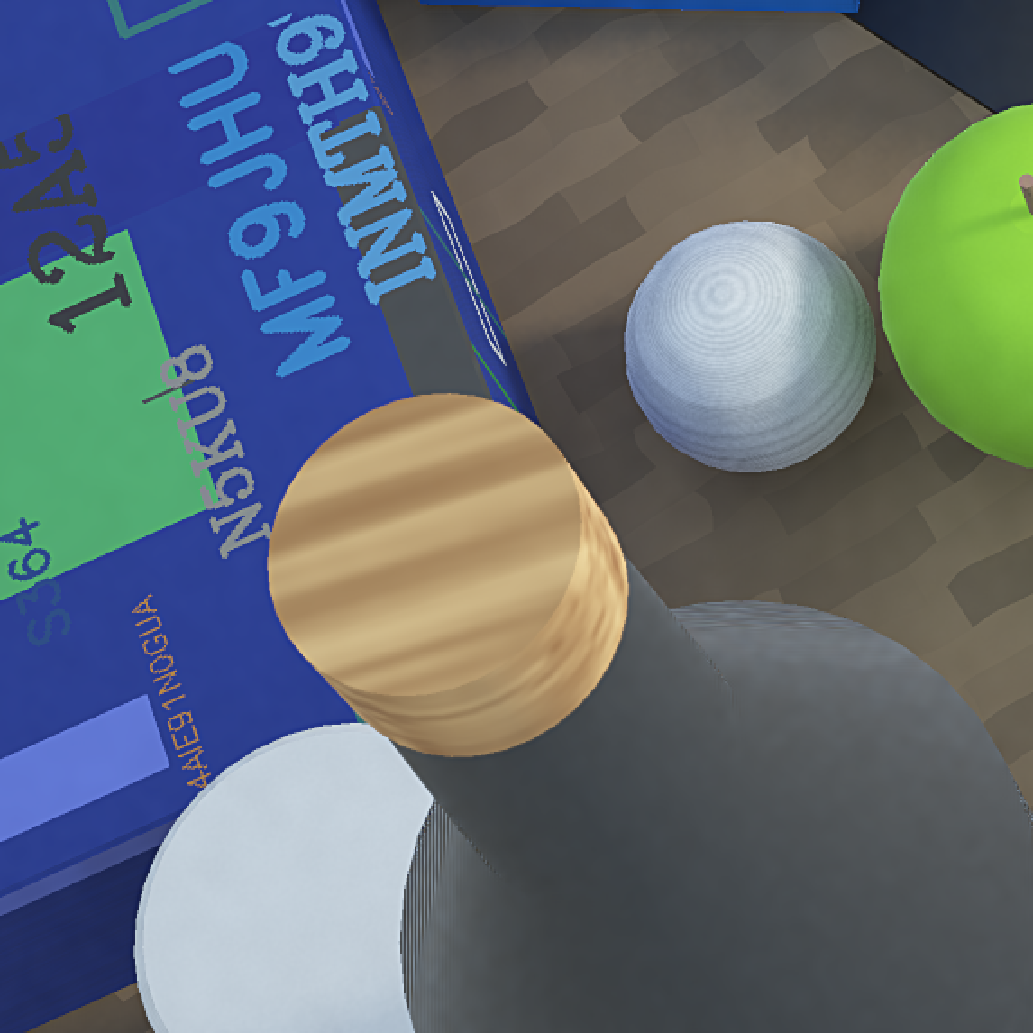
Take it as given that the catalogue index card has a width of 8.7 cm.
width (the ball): 4.2 cm
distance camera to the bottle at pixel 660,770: 40.9 cm
